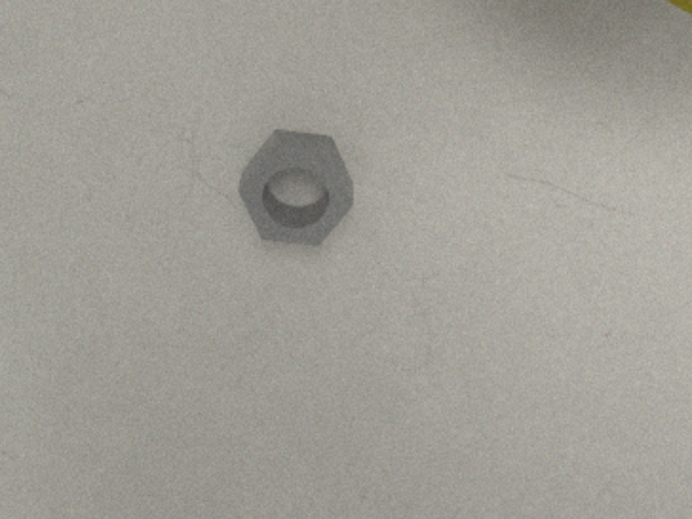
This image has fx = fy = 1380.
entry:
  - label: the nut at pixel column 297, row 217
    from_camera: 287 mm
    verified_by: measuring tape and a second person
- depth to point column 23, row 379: 312 mm.
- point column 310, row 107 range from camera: 282 mm.
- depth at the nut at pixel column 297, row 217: 287 mm.
